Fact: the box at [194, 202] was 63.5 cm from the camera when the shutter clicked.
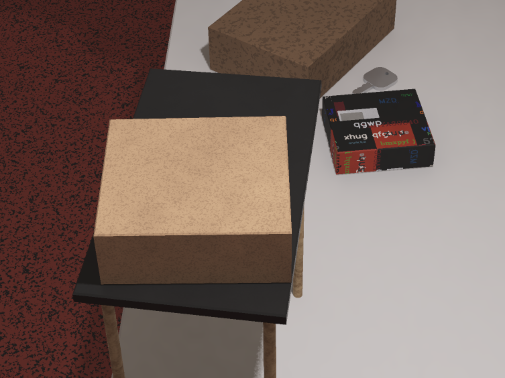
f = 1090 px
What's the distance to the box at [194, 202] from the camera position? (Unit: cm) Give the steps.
Distance = 63.5 cm (given)
So the depth is 63.5 cm.
